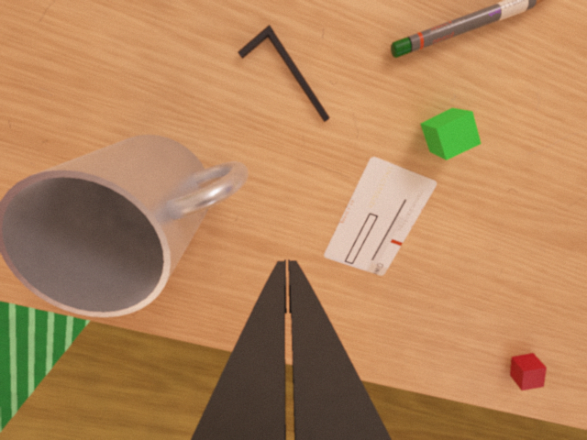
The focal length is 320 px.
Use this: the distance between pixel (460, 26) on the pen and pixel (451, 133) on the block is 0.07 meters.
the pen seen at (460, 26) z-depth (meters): 0.21
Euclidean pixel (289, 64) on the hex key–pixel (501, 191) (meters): 0.21
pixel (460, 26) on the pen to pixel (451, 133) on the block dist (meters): 0.07
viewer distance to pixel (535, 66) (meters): 0.23
